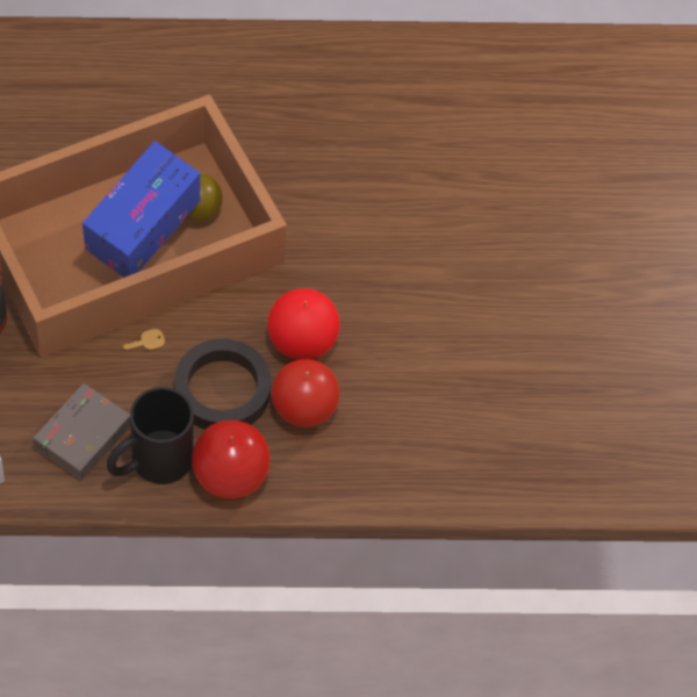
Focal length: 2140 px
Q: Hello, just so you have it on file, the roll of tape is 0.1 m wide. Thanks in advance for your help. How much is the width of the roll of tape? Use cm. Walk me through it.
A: True size = 10.0 cm (from the question)
So the width is 10.0 cm.
